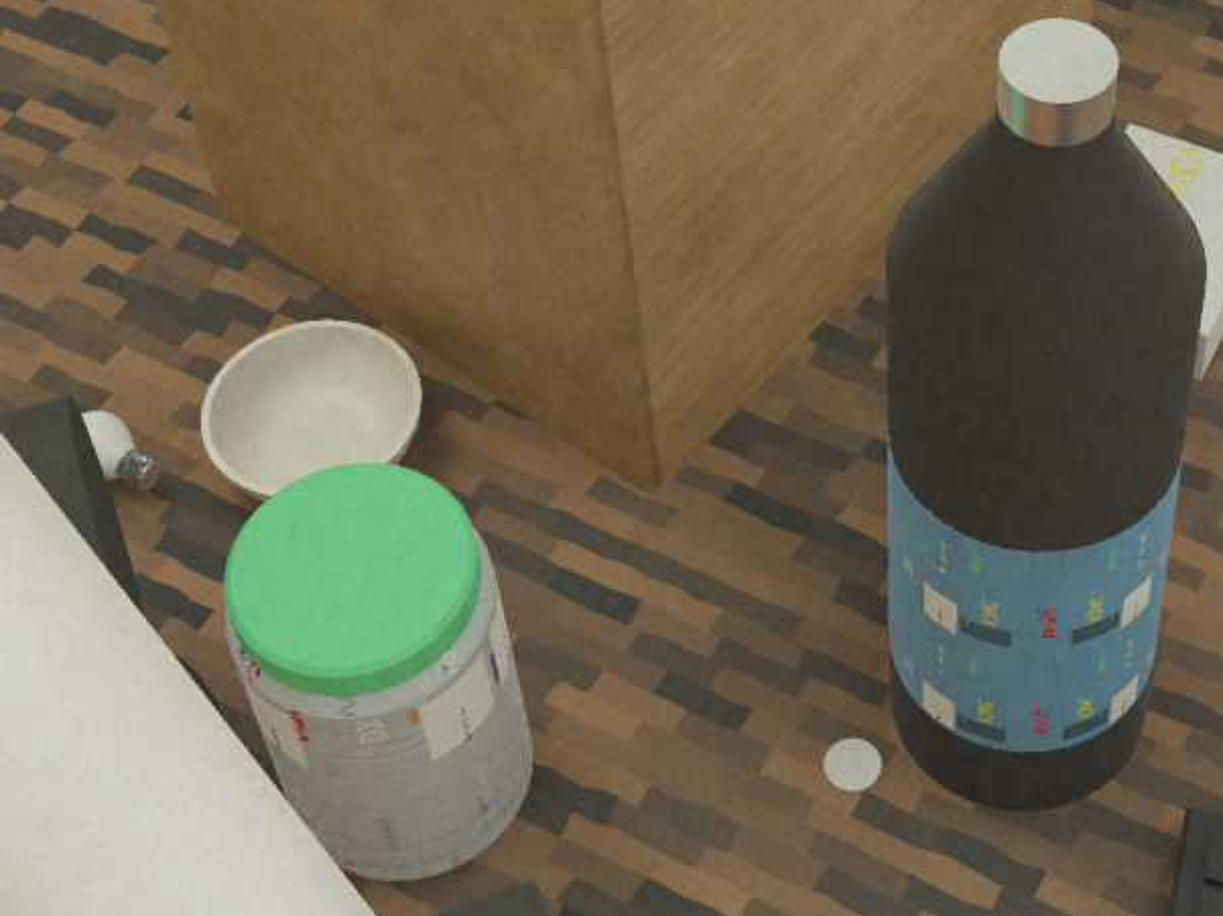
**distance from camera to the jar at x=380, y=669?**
Somewhere near 0.722 meters.

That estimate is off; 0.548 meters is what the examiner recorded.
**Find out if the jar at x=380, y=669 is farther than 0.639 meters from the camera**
nope

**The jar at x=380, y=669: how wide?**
0.06 meters

